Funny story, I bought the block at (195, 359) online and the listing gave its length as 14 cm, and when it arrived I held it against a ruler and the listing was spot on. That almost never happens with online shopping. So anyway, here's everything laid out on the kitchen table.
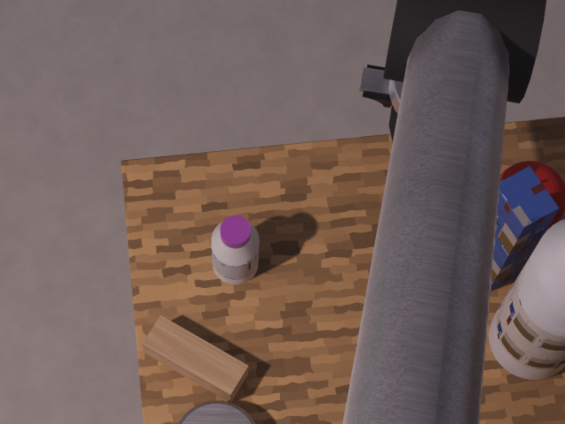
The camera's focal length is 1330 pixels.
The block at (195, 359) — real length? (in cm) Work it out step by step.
Physical size = 14.0 cm, as given
No estimate is needed, so the answer is 14.0 cm.
